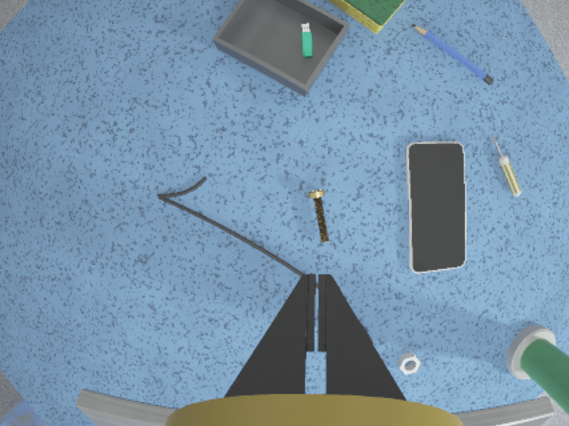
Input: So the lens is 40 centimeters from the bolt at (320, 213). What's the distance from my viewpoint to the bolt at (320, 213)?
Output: 40 centimeters.
